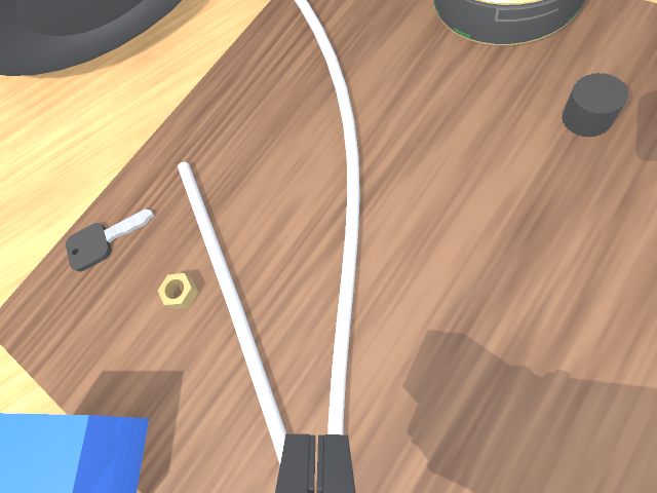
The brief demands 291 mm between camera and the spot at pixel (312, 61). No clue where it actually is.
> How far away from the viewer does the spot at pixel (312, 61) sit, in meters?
around 0.278 m
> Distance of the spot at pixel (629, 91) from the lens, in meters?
around 0.228 m
